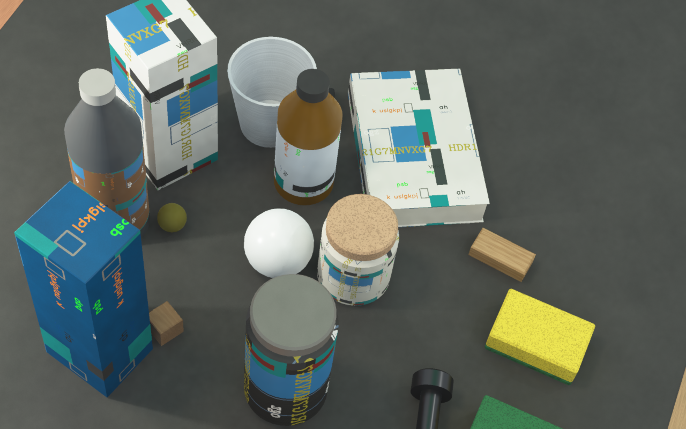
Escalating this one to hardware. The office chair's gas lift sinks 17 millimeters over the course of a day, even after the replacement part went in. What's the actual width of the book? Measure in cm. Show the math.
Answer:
Depth ~ 125.6 cm
Opposite edges: (357, 157), (475, 138)
Size in pixels = sqrt((475 - 357)**2 + (157 - 138)**2) = 120 px
Focal length ~ 1230 px
Physical size = depth * size in pixels / focal length = 125.6 * 120 / 1230 = 12.3 cm
